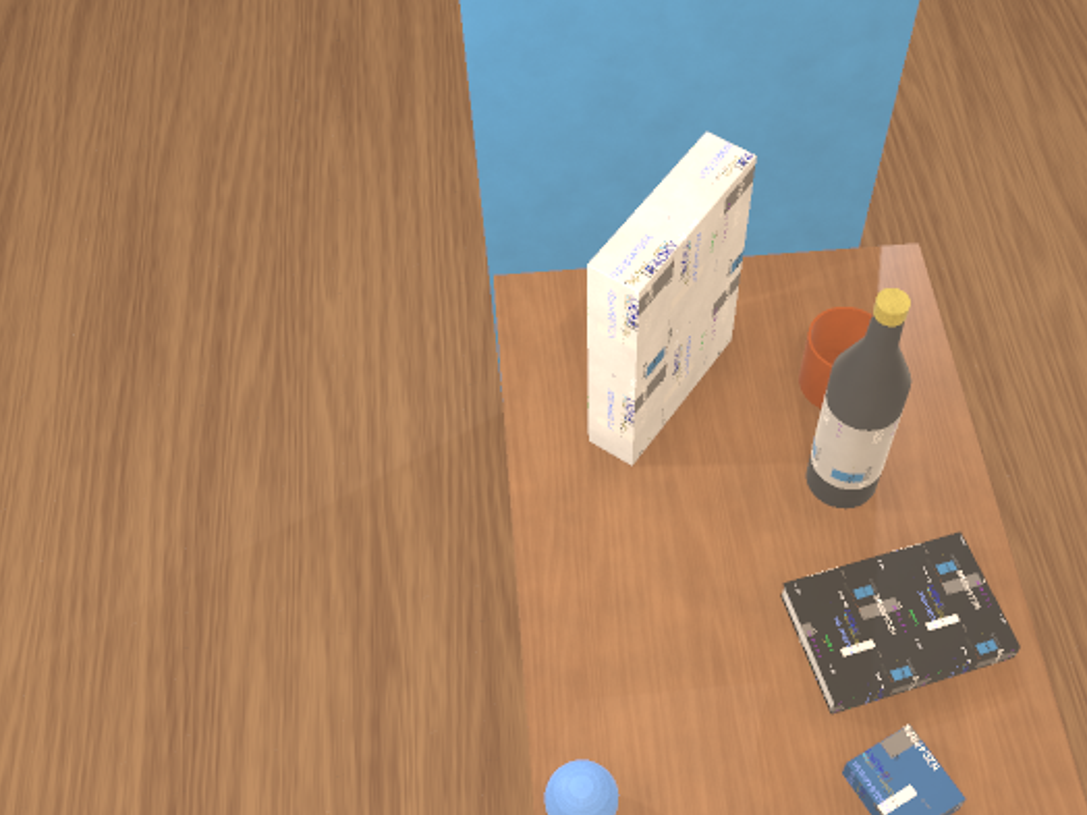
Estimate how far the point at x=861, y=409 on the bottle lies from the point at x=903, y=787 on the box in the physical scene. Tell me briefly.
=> Estimated: 347 millimetres.
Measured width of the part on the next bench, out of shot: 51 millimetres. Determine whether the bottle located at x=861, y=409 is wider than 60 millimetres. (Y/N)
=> Y.
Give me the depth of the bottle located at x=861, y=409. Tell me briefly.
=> Somewhere near 1263 millimetres.
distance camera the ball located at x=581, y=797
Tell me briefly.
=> I'd say 1179 millimetres.
